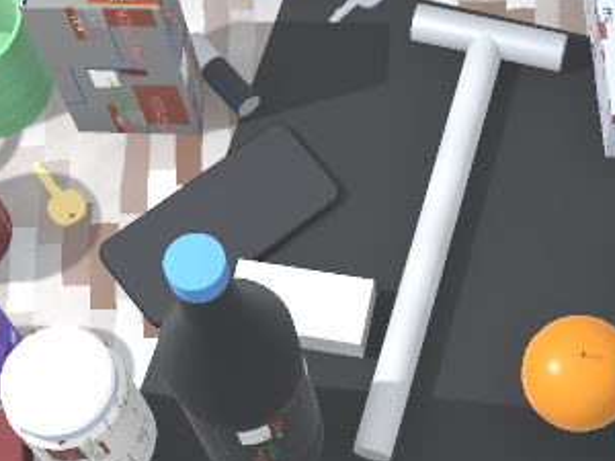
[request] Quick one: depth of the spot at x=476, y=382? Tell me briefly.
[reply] 106.5 centimetres or so.
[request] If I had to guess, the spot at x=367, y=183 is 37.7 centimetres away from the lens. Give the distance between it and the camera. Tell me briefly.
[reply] About 113.1 centimetres from the camera.
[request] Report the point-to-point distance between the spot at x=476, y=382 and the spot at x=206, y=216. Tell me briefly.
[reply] About 22 centimetres, straight-line.
